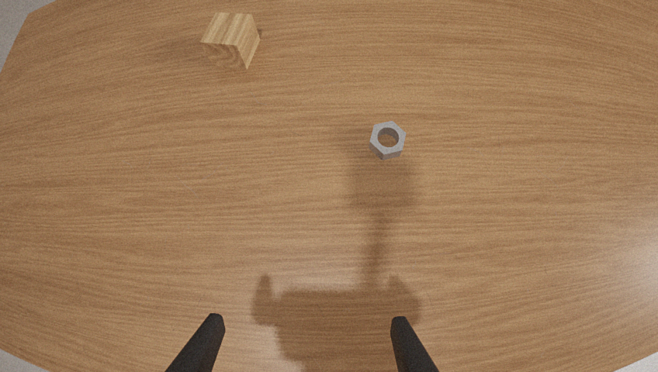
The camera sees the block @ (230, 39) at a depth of 10.2 inches.
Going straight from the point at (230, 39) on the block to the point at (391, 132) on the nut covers 6.1 inches.
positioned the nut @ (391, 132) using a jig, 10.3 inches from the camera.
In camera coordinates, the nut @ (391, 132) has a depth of 10.3 inches.
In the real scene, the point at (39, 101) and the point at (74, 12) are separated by 6.1 inches, point to point.
